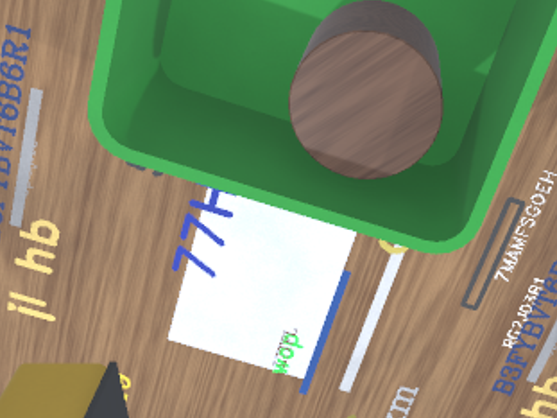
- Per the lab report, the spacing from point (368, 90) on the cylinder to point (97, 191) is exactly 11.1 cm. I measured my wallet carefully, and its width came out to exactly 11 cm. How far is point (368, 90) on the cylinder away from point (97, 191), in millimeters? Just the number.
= 111
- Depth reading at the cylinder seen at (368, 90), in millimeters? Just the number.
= 219
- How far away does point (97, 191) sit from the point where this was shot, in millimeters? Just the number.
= 291
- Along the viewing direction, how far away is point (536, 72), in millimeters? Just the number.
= 196
